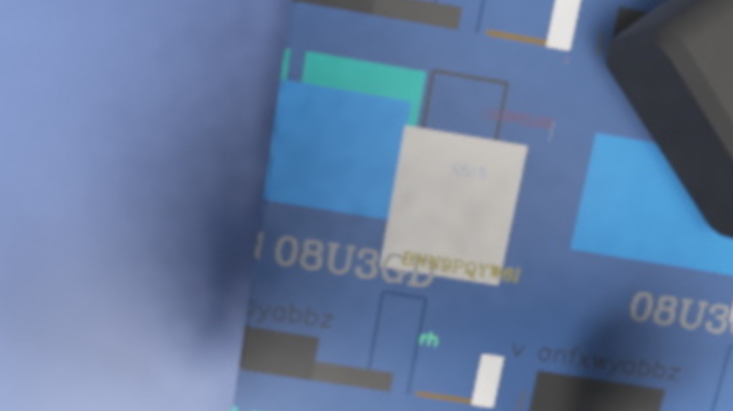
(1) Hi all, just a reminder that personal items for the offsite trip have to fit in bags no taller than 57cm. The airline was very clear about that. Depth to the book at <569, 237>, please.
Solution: ~11.6cm
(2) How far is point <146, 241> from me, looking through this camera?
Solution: ~12.7cm
